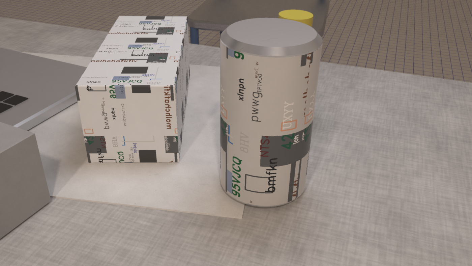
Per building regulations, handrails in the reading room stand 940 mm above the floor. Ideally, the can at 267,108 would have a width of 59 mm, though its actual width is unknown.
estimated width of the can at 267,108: 63 mm
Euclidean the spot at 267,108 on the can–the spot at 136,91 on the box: 112 mm
